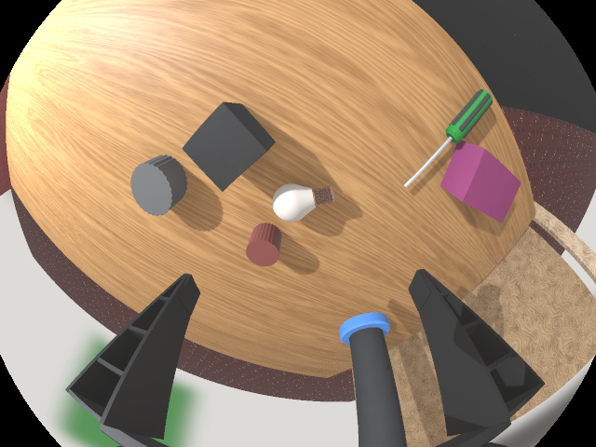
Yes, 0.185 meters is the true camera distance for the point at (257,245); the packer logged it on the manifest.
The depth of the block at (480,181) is 0.133 meters.
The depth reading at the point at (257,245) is 0.185 meters.
